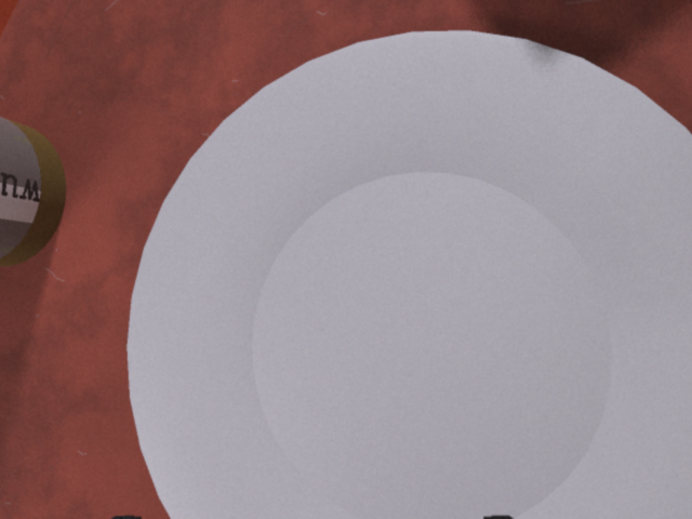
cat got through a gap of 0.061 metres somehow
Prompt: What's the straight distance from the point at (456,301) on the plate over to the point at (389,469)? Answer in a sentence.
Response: Between the point at (456,301) on the plate and the point at (389,469), the distance is 0.068 metres.

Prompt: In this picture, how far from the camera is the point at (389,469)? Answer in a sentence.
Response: The camera is separated from the point at (389,469) by 0.22 metres.

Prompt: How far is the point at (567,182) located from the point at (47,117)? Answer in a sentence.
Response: Measured in 3D, the distance from the point at (567,182) to the point at (47,117) is 0.229 metres.

